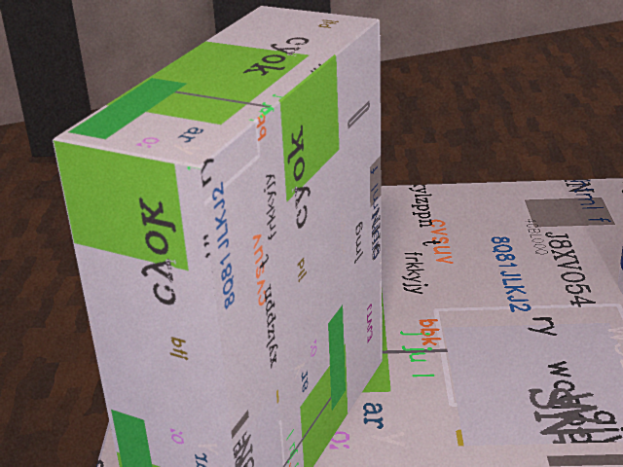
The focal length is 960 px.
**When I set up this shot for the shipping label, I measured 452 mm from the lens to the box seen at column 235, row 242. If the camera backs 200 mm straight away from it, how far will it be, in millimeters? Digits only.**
652

